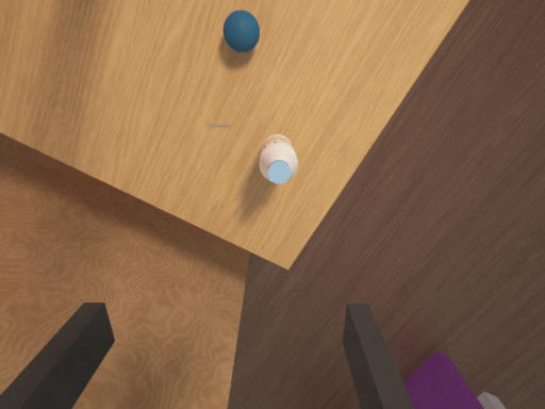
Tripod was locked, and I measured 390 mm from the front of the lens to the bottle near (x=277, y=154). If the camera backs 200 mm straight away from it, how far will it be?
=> 590 mm
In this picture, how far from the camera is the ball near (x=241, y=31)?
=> Roughly 411 mm
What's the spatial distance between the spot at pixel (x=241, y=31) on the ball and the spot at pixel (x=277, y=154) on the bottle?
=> Roughly 192 mm
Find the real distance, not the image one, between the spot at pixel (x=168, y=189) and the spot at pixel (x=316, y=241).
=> Roughly 1149 mm
